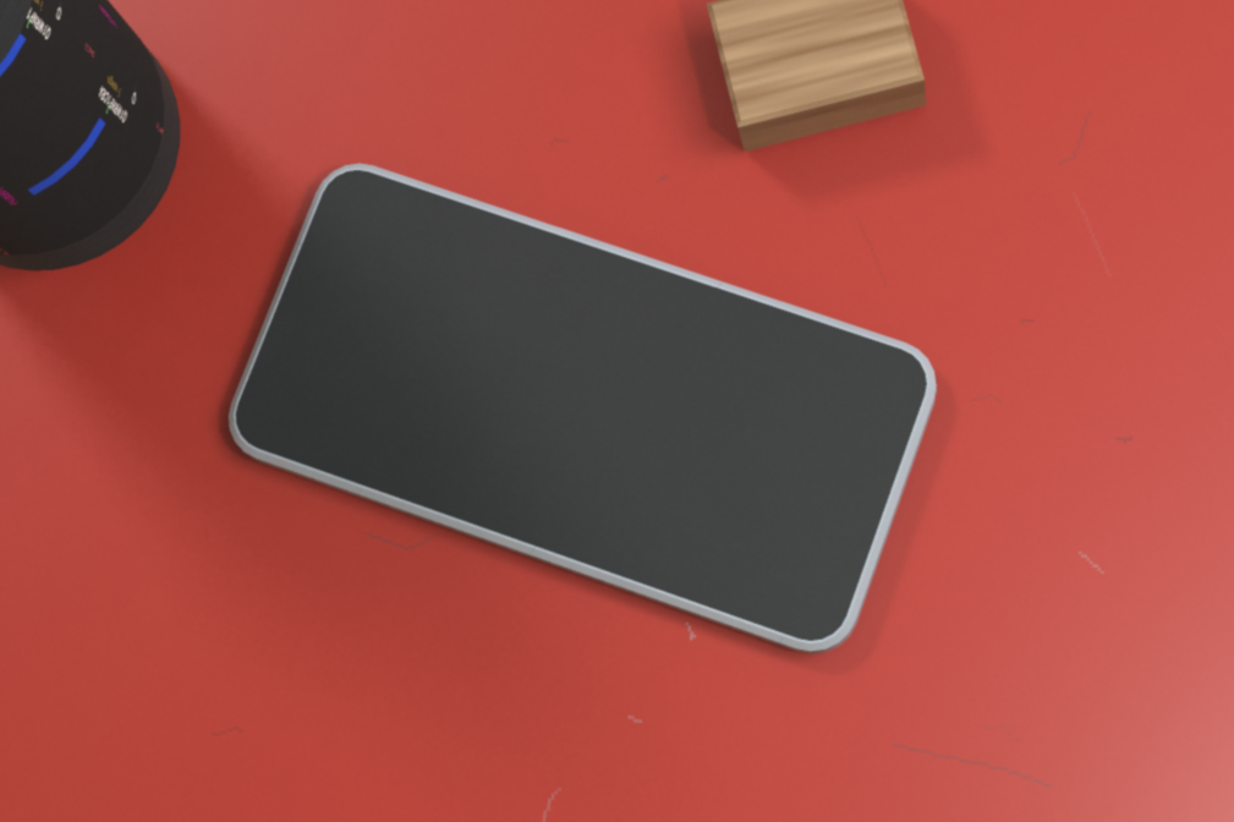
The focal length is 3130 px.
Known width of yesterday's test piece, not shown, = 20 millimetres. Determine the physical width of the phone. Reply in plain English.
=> The width of the phone is 73 millimetres.
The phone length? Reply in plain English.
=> The overall length of the phone works out to 151 millimetres.
